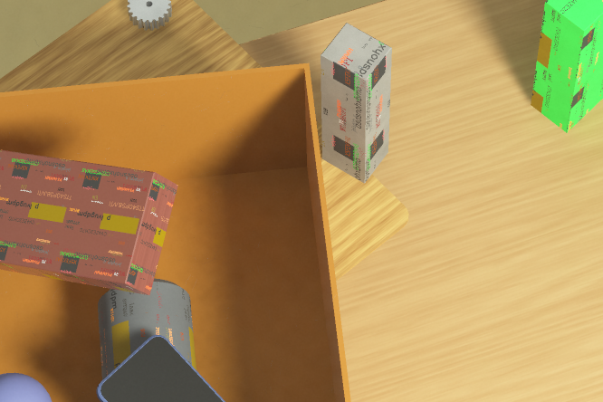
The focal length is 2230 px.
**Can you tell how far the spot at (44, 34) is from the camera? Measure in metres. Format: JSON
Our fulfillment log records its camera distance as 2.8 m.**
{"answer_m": 2.8}

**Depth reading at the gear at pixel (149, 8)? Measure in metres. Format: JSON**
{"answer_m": 1.96}

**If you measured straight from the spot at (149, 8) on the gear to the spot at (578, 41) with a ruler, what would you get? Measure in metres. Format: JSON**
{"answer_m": 0.4}

